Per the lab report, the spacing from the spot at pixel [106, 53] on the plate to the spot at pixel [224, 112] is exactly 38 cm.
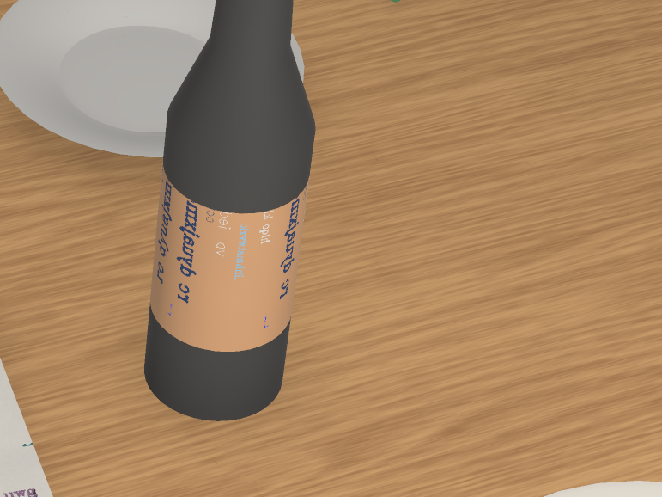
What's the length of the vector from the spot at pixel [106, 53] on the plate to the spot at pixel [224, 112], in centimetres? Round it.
38 cm

